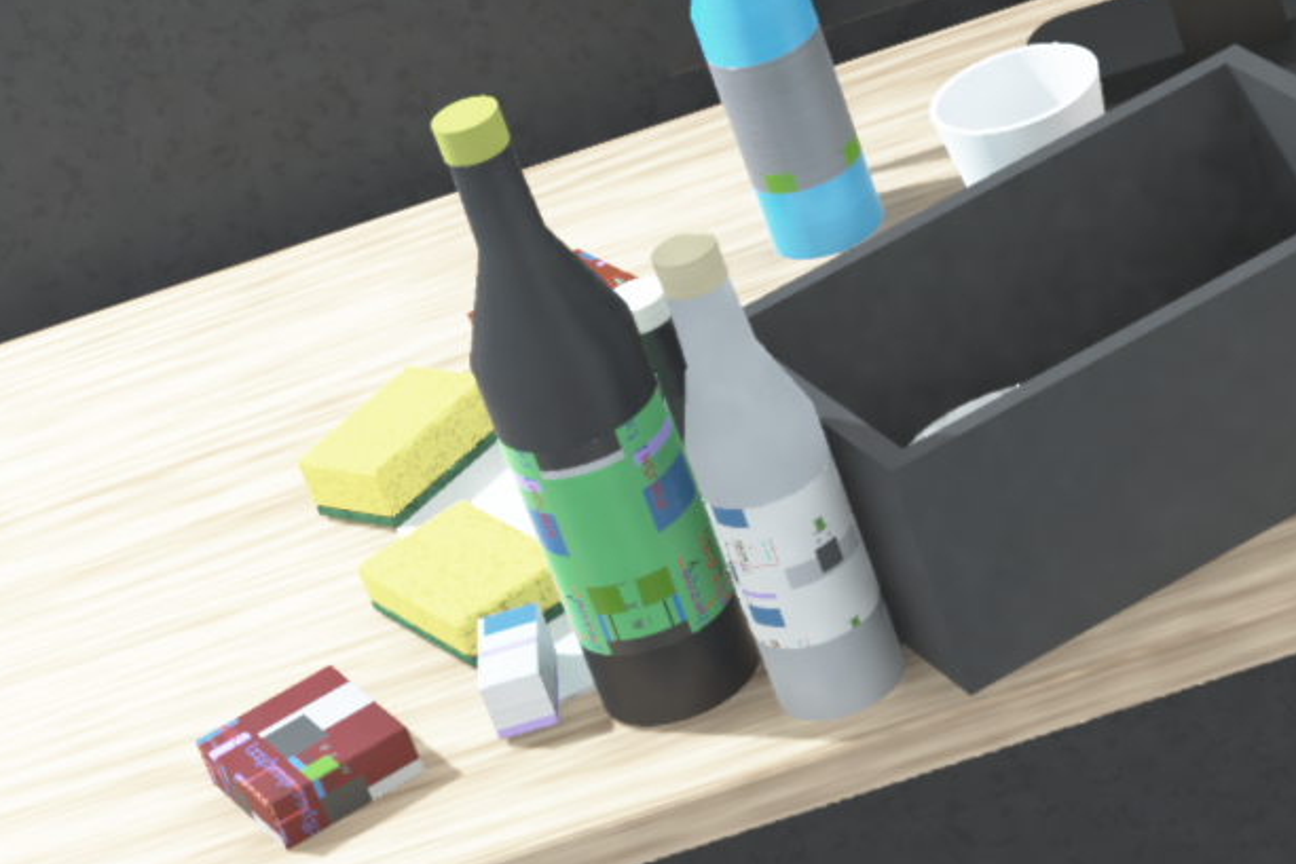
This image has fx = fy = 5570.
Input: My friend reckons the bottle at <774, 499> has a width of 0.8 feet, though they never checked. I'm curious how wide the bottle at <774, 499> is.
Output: approximately 0.2 feet
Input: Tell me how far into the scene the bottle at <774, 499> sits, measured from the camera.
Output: approximately 8 feet
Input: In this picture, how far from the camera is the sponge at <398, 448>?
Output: approximately 9 feet
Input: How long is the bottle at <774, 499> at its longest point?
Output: approximately 0.8 feet
